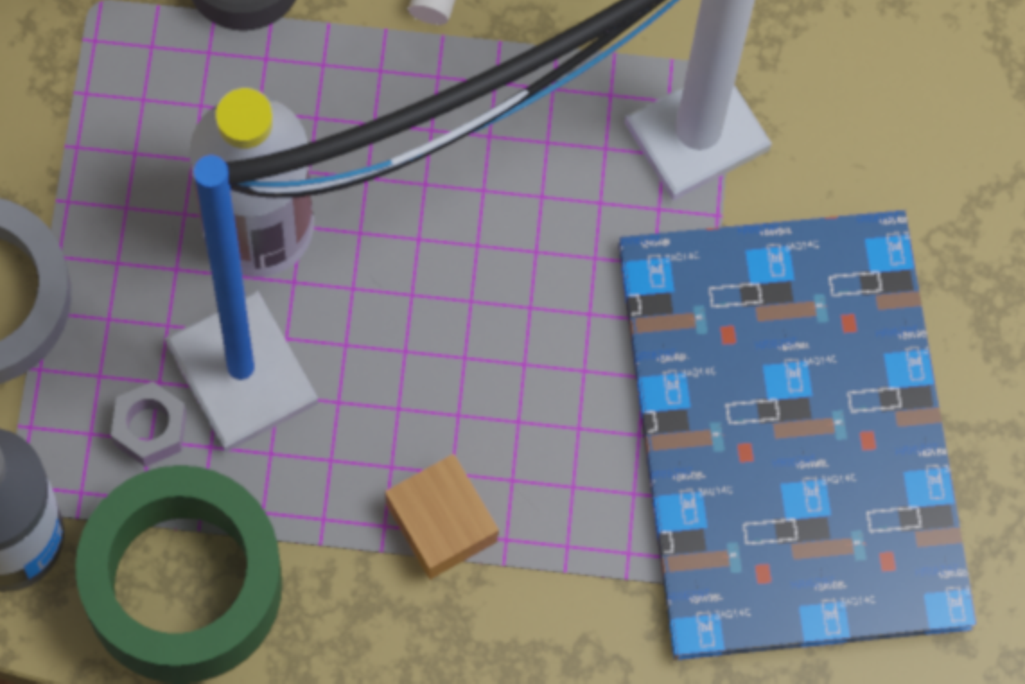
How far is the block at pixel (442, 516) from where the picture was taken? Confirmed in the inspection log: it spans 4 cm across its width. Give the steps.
Actual span = 4.0 cm (given)
Endpoints: (406, 536), (478, 495)
Span in pixels = √((478 − 406)² + (536 − 495)²) = 83 px
Focal length ≈ 3220 px
Depth = focal length × actual span / span in pixels = 3220 × 4.0 / 83 = 155.2 cm
